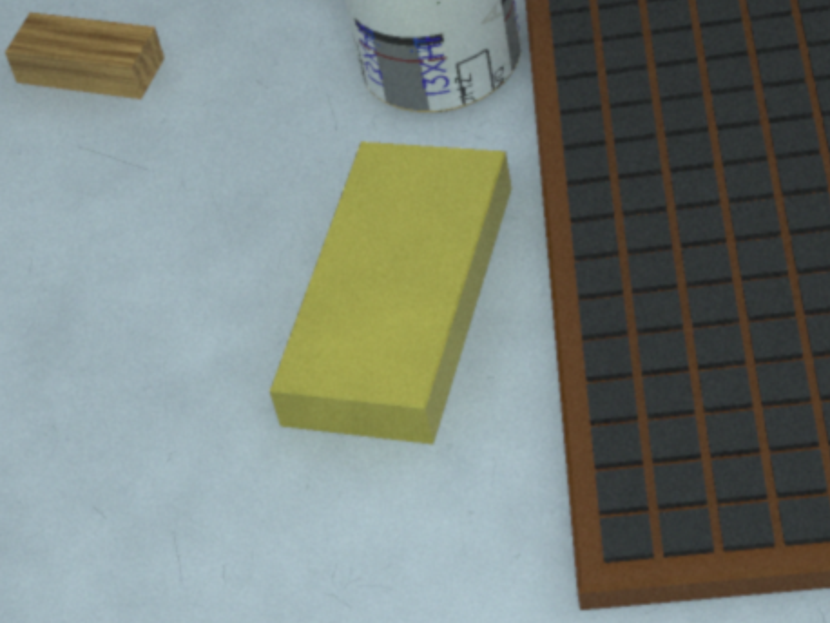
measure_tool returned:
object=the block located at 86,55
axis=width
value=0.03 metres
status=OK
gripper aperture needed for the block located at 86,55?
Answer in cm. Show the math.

Real span ≈ 3.0 cm (given)
So the width is 3.0 cm.
